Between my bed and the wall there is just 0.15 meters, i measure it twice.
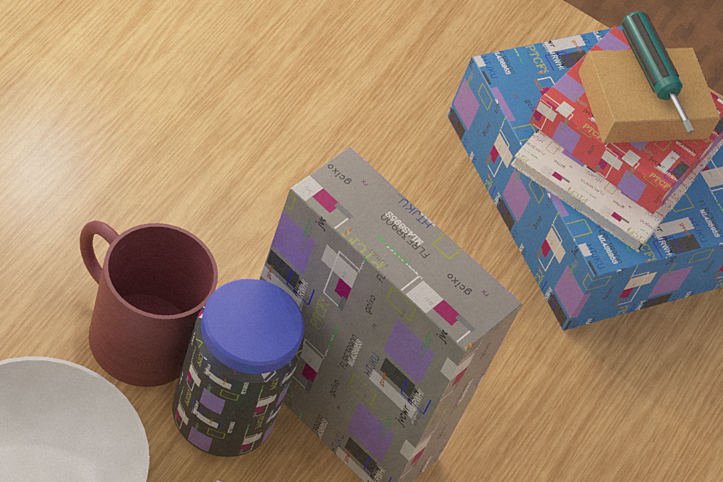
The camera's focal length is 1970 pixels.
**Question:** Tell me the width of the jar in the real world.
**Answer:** 0.07 meters.

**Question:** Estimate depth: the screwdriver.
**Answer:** 1.51 meters.

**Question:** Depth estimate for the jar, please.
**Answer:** 1.33 meters.

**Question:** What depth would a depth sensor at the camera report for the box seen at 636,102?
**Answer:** 1.51 meters.

